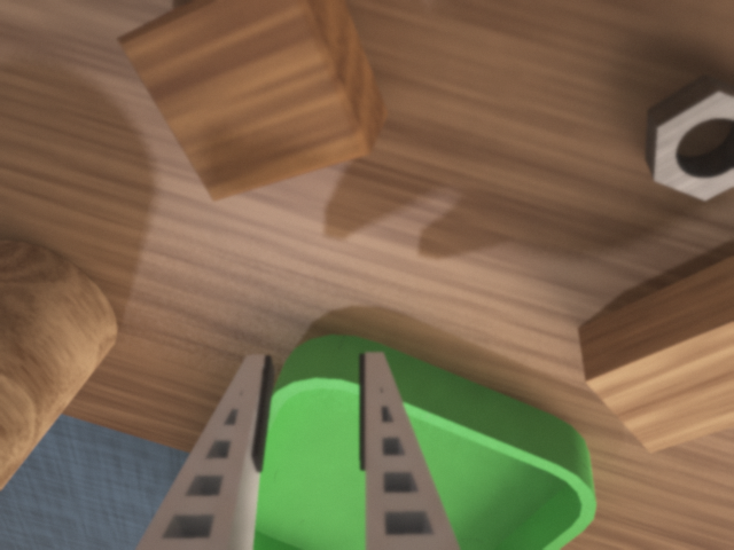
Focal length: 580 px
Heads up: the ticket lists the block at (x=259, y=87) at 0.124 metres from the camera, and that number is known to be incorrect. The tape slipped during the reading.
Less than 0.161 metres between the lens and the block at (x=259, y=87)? yes
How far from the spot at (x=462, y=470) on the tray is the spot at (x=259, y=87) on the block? approx. 0.142 metres
